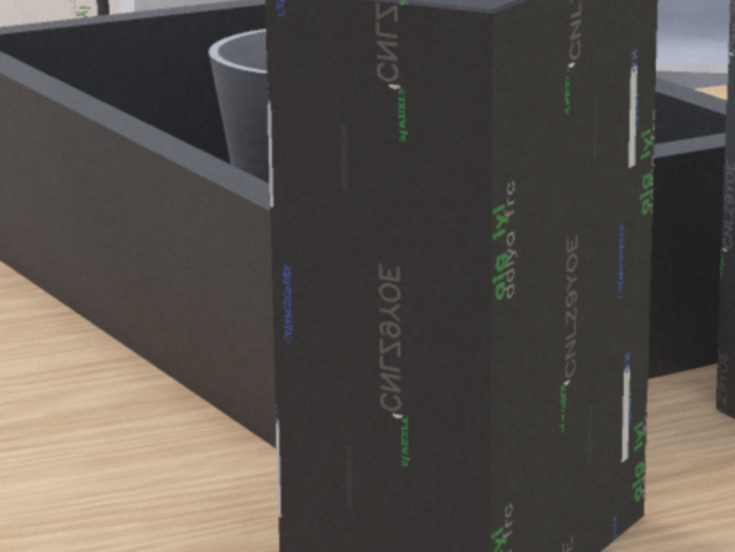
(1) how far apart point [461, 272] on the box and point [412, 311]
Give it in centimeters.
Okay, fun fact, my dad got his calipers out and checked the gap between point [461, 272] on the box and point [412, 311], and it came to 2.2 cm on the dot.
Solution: 2.2
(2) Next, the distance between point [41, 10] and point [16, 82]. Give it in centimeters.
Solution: 340.4
